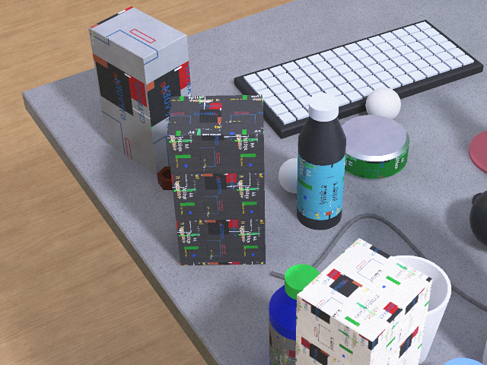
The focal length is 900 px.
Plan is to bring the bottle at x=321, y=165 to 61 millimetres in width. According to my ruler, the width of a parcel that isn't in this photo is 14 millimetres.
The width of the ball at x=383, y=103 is 41 millimetres.
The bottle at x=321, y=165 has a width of 47 millimetres.
